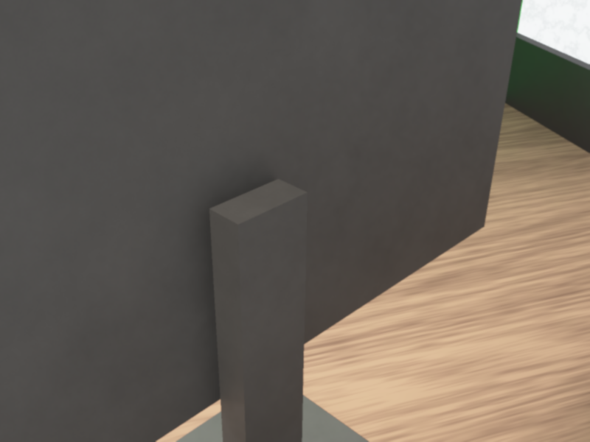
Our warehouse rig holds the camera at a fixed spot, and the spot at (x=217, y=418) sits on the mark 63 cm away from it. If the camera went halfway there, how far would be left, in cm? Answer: 31.5
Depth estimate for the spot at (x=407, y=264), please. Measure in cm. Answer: 60.4
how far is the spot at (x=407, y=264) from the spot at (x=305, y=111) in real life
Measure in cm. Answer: 21.7
